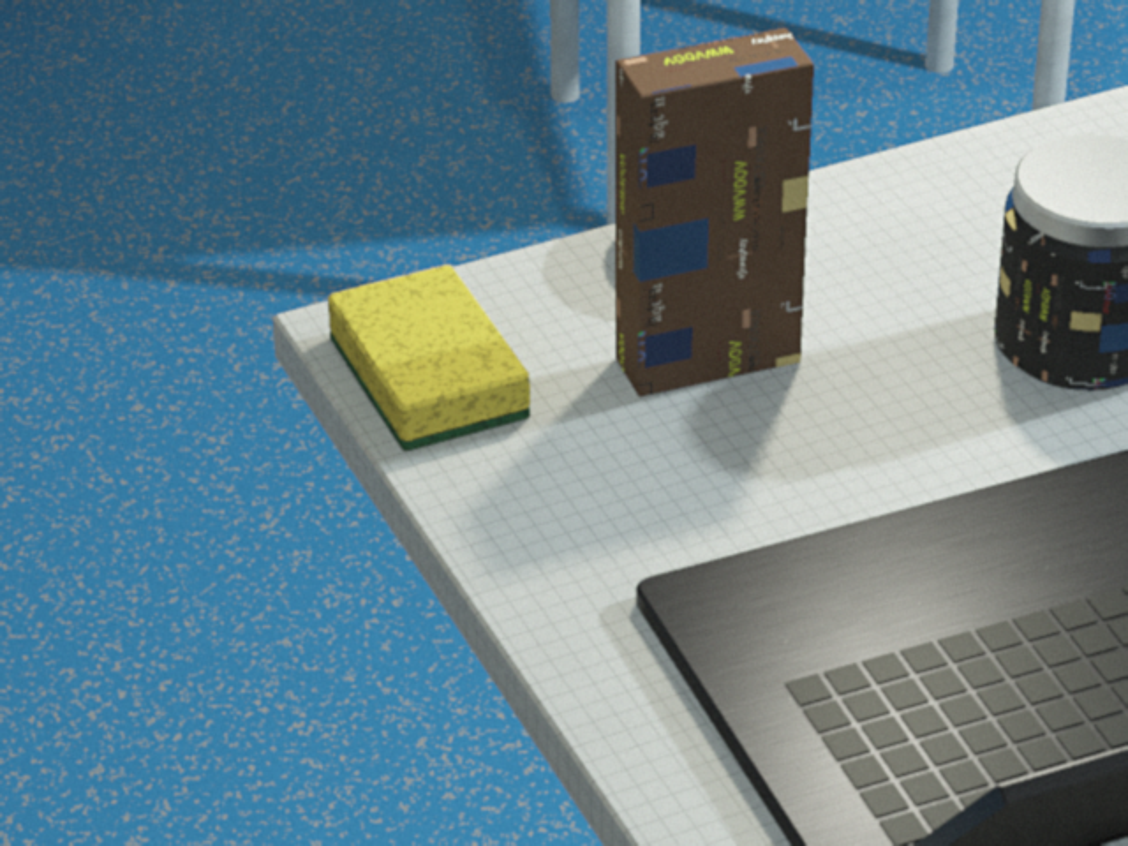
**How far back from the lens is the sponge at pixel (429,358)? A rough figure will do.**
Close to 1.7 m.

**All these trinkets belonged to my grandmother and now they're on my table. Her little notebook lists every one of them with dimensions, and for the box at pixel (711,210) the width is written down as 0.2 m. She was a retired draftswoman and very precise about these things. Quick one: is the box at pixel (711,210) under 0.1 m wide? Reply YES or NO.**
NO

